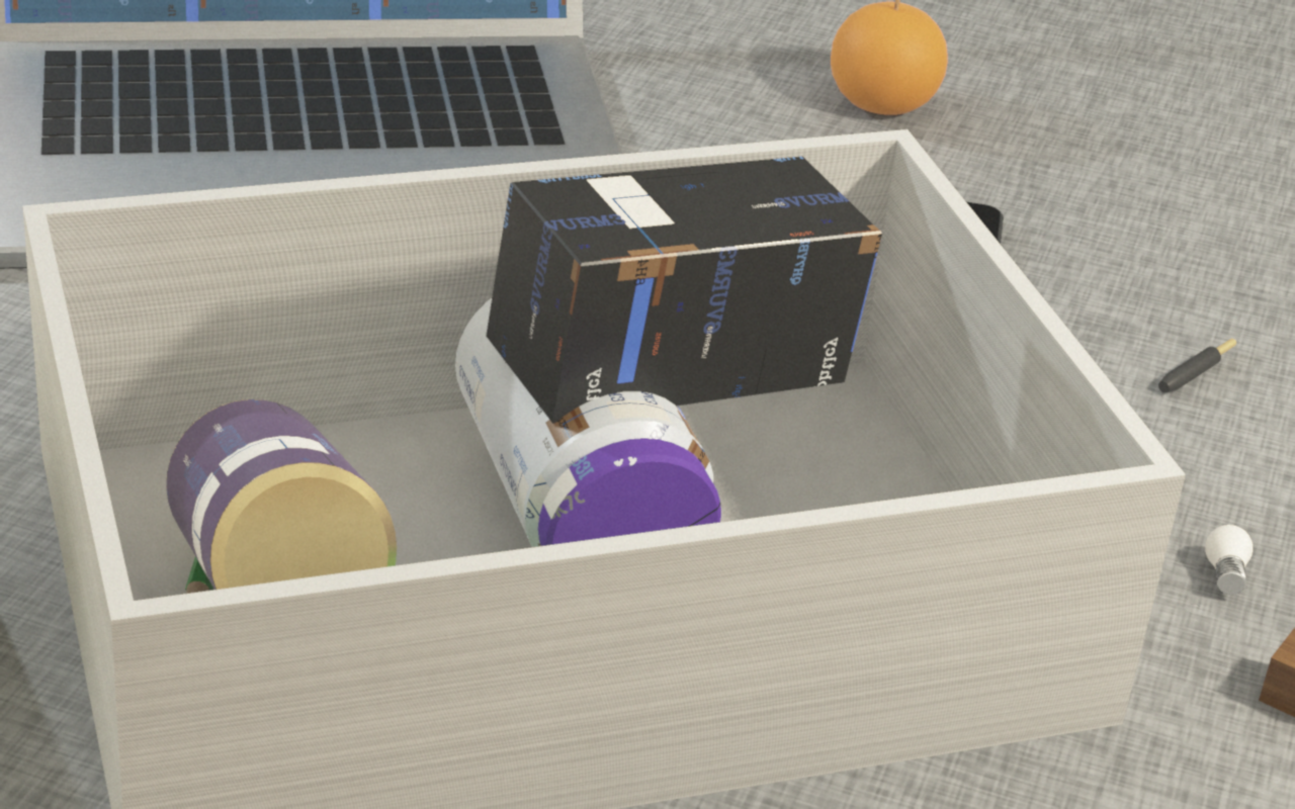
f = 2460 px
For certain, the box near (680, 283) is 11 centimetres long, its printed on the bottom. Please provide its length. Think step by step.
Physical size = 11.0 cm (given)
Answer: 11.0 cm
